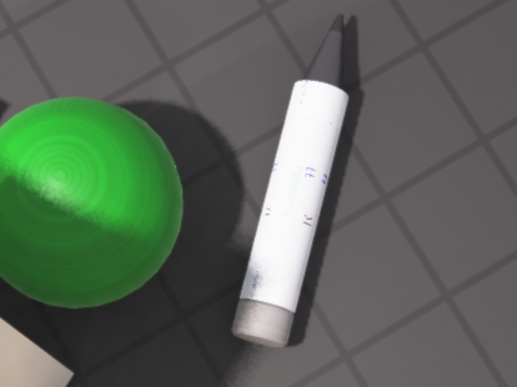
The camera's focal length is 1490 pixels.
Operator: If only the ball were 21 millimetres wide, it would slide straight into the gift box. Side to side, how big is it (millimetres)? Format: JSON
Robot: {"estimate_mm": 64}
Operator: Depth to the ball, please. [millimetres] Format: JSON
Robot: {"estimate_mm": 438}
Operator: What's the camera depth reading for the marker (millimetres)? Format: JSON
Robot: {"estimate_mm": 487}
